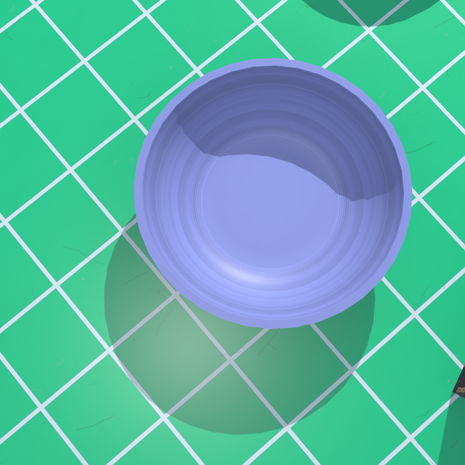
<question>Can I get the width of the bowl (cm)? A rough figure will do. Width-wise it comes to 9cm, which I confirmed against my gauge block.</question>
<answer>9cm</answer>
